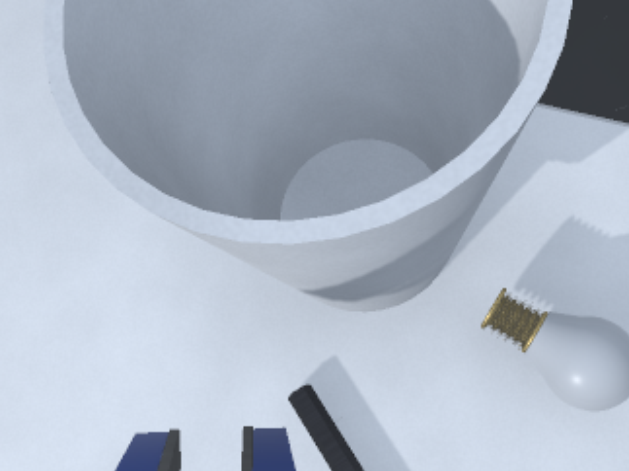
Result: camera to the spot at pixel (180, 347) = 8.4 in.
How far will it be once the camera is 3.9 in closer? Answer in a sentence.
It works out to 4.5 in.
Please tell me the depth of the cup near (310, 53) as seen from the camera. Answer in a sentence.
The camera is 7 in from the cup near (310, 53).
